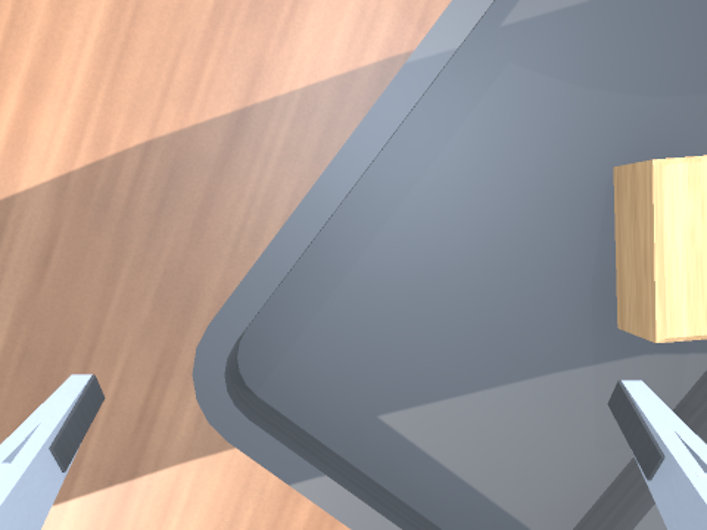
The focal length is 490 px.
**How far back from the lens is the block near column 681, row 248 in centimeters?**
11.2 cm

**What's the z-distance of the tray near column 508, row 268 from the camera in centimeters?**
13.1 cm

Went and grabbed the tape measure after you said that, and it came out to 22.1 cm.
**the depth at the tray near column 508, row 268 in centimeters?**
22.1 cm

